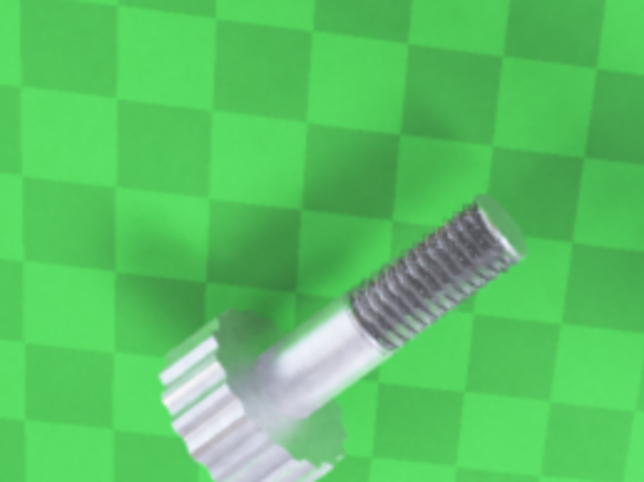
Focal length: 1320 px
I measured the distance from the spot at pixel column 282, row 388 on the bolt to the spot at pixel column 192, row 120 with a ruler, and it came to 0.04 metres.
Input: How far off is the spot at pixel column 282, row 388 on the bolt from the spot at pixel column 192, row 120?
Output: It's 0.04 metres.
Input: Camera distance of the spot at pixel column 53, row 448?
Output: 0.216 metres.
